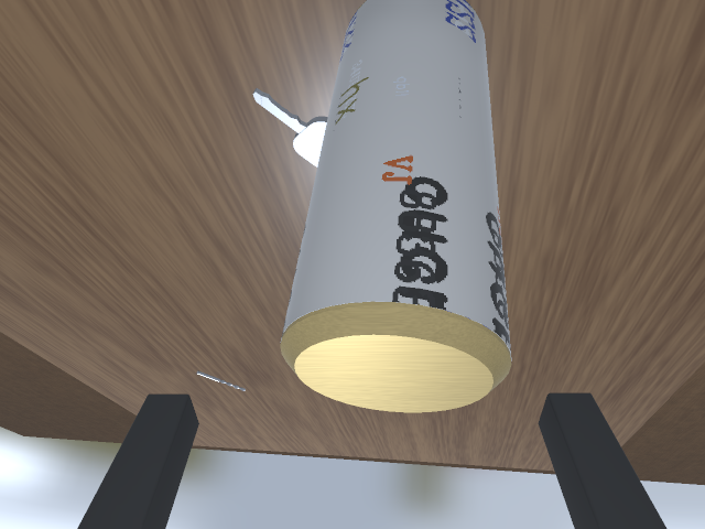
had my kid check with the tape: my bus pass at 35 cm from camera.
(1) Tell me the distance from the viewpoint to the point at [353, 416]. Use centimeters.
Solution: 57 cm
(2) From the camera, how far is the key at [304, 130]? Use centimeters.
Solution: 22.1 cm
